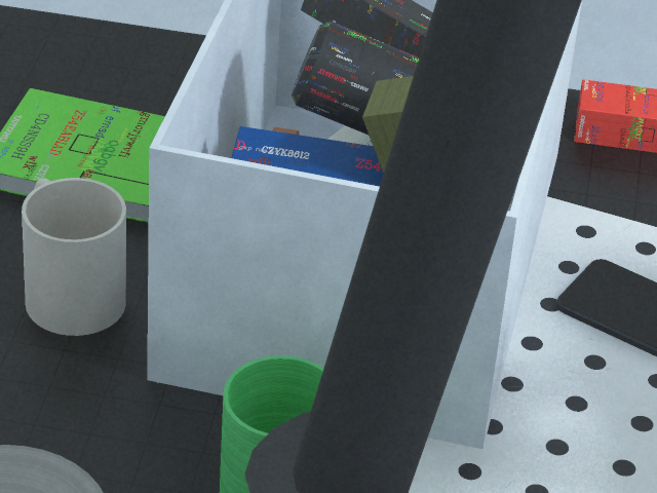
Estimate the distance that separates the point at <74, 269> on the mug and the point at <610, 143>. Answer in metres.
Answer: 0.53 m
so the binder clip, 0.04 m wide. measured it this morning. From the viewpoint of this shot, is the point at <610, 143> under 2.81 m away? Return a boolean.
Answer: True
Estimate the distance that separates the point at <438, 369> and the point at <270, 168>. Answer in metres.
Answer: 0.33 m
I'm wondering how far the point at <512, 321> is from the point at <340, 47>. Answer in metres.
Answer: 0.26 m
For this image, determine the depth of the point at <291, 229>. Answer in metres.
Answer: 1.51 m
